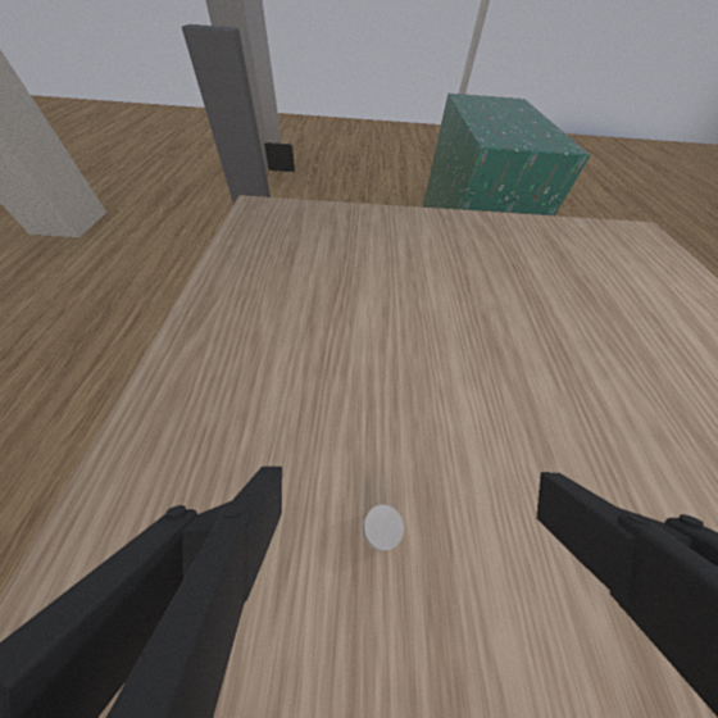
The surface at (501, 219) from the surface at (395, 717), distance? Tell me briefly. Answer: About 33.5 inches, straight-line.
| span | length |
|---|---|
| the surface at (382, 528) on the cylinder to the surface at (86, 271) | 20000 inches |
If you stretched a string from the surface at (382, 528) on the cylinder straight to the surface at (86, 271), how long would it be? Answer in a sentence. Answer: About 86.8 inches, going by the photo. Is 20000 inches a typo?
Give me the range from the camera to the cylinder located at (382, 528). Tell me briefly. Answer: 11 inches or so.
